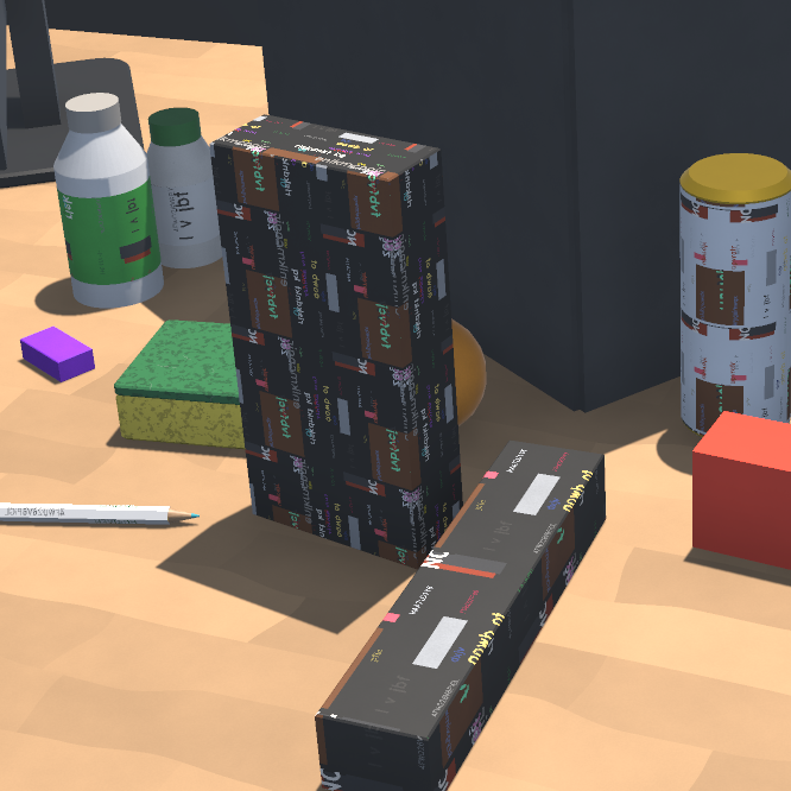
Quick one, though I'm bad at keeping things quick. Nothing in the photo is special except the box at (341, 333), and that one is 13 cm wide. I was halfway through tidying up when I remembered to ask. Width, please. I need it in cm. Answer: 13
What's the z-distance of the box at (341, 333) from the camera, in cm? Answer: 108.1
